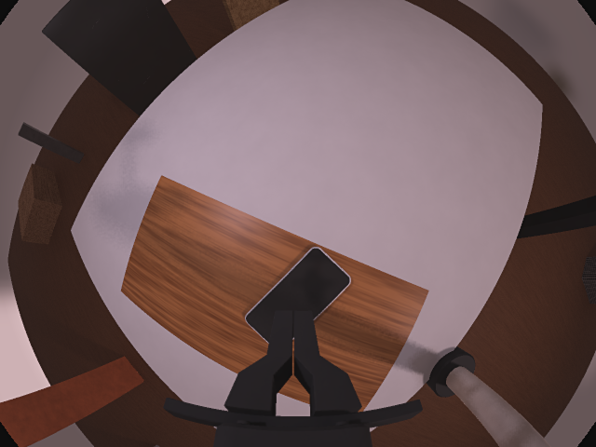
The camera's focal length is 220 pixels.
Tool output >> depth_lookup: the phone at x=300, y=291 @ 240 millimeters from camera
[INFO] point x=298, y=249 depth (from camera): 254 millimeters
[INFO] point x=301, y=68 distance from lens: 294 millimeters
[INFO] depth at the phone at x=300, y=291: 240 millimeters
